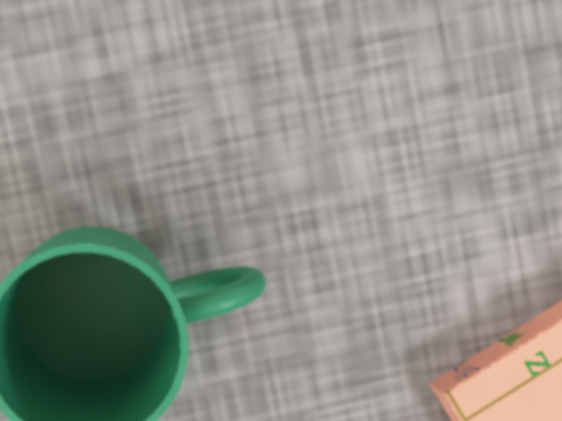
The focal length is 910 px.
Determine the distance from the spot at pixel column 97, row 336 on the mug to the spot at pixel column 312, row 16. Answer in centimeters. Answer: 17.5
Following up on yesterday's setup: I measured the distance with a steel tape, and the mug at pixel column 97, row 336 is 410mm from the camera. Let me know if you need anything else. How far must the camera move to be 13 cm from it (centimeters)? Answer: 28
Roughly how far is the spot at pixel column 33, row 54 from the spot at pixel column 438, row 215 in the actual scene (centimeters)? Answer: 20
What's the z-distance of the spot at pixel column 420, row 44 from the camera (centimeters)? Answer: 43.4
